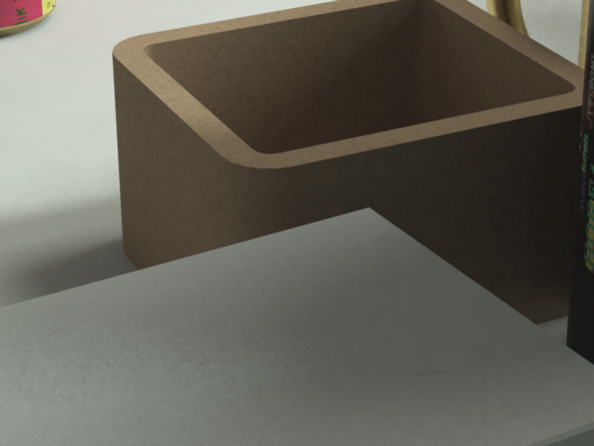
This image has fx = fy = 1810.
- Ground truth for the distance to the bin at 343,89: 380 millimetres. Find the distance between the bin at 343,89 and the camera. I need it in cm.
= 38
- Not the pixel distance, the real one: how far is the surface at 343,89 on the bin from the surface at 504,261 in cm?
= 6.5
